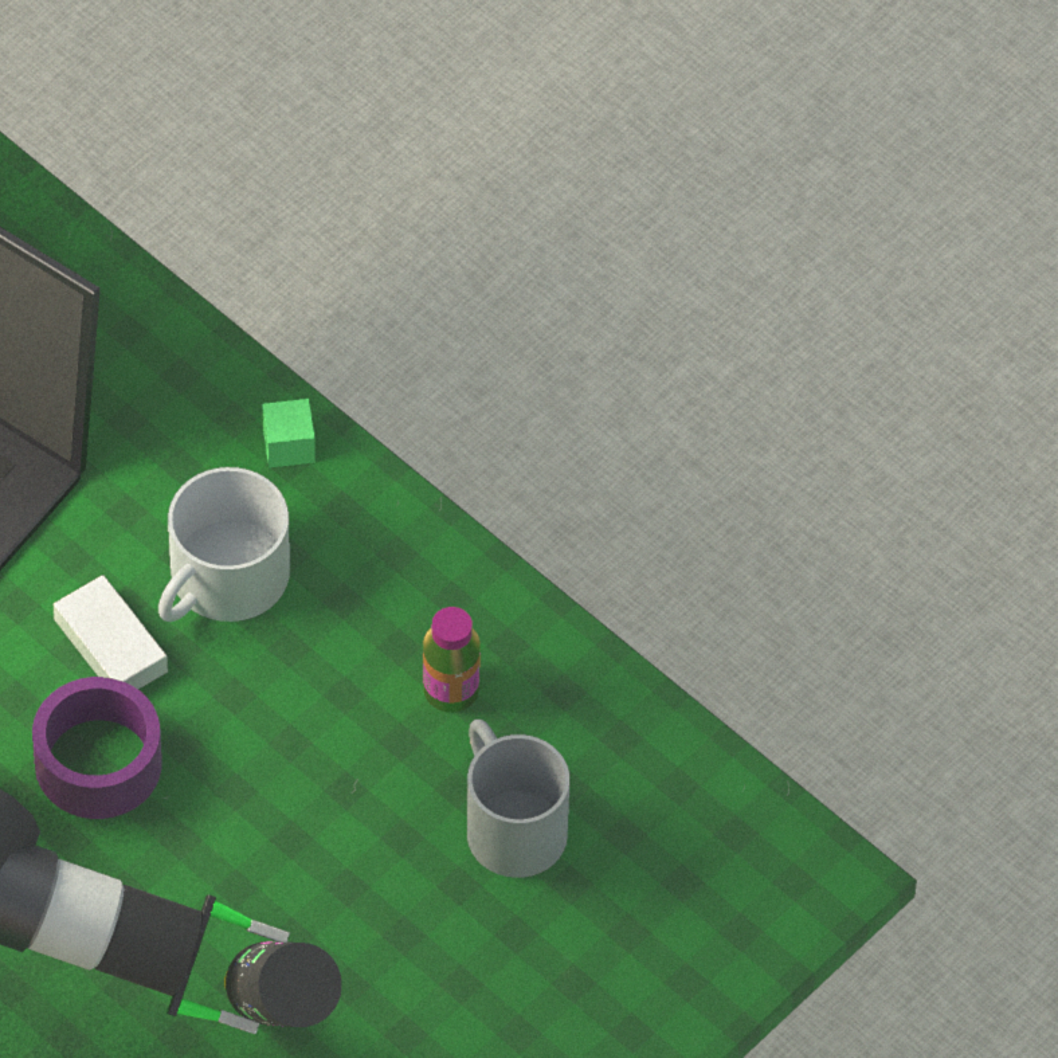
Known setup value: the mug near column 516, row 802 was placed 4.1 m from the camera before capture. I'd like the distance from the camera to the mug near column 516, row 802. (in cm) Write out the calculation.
Depth = 410.0 cm (your figure)
There's nothing to calculate: the depth is 410.0 cm.
